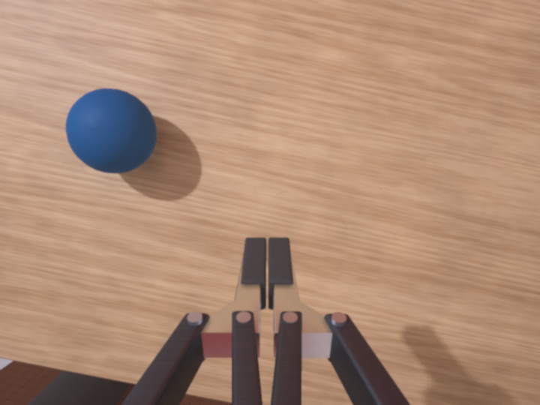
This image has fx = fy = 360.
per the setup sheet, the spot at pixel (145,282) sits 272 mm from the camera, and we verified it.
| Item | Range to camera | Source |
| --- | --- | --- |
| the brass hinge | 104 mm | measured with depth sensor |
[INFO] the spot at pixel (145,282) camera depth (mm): 272
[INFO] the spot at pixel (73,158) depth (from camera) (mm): 267
